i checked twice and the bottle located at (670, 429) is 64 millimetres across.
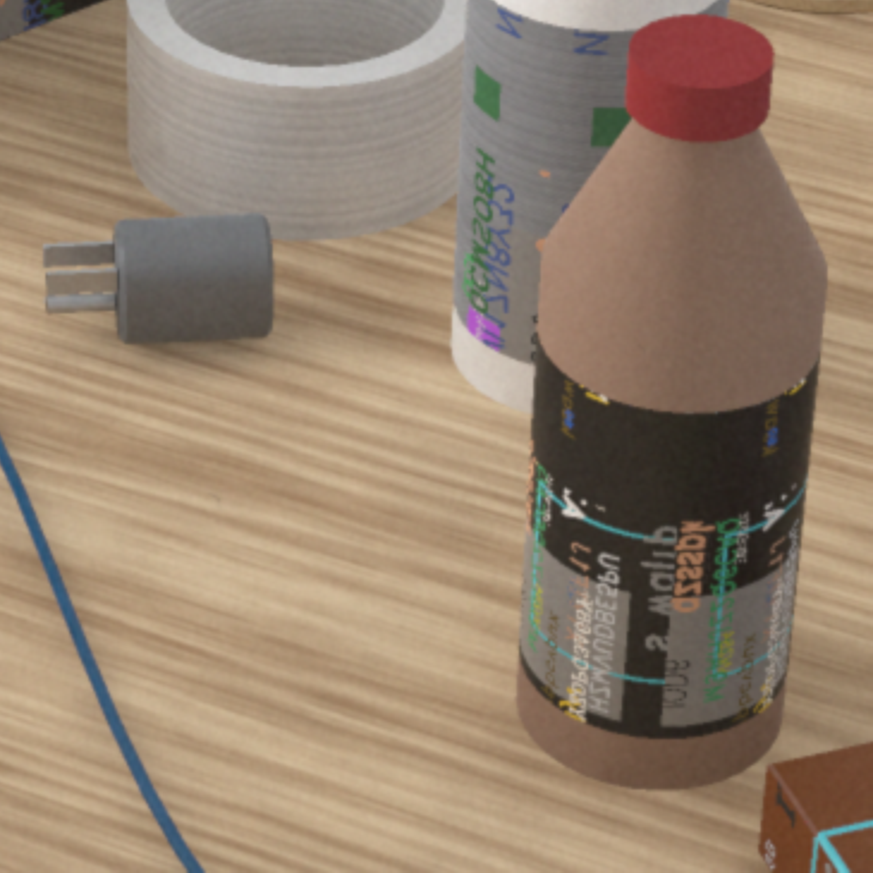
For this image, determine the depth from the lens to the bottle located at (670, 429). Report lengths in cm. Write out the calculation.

Physical size = 6.4 cm (your figure)
Edge pixels: (534, 392), (813, 412)
Size in pixels = √((813 - 534)² + (412 - 392)²) = 280 px
Focal length ≈ 4270 px
Depth = focal length · physical size / size in pixels = 4270 · 6.4 / 280 = 97.6 cm
